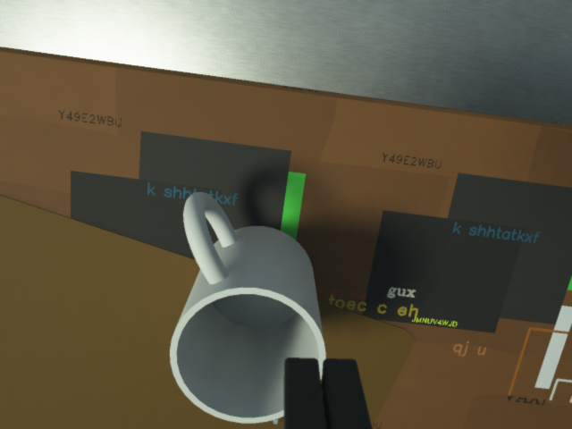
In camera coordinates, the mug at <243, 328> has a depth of 0.294 metres.
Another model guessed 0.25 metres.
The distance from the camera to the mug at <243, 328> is 0.294 metres.
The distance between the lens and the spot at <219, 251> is 0.256 metres.
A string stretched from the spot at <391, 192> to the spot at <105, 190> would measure 0.168 metres.
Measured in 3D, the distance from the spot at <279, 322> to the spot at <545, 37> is 1.153 metres.
